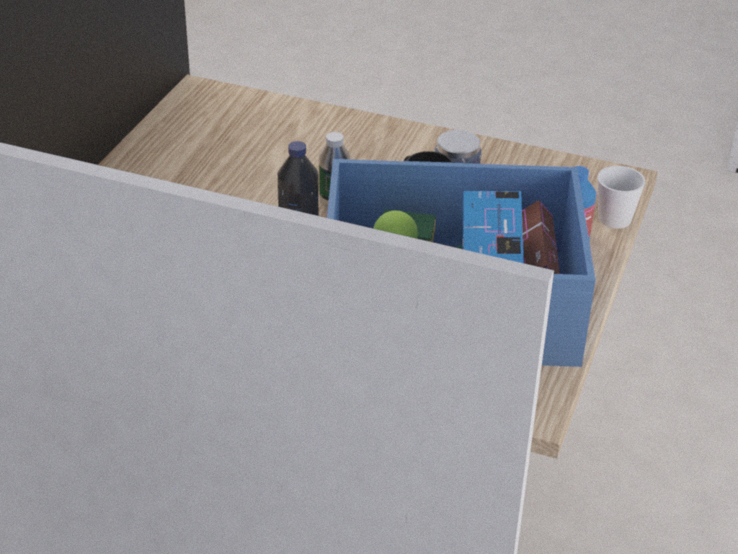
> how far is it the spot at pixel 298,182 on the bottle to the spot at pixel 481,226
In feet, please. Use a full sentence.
From the spot at pixel 298,182 on the bottle to the spot at pixel 481,226 it is 1.1 ft.
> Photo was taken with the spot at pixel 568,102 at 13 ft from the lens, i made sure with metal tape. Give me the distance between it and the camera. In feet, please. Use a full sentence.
The camera sees the spot at pixel 568,102 at a depth of 13 ft.
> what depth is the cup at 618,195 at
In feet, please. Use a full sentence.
The range from the camera to the cup at 618,195 is 7.4 ft.
